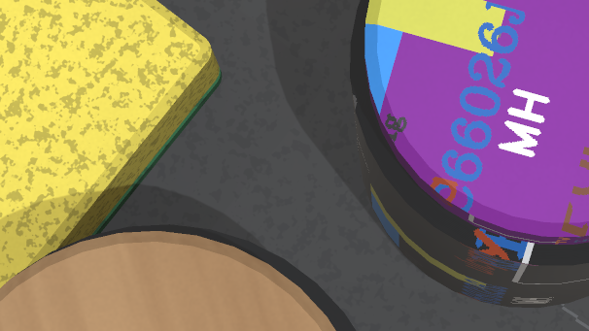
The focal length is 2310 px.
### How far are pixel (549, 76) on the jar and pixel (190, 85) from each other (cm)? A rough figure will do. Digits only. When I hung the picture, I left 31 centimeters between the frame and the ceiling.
11

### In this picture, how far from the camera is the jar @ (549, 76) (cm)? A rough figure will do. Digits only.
36

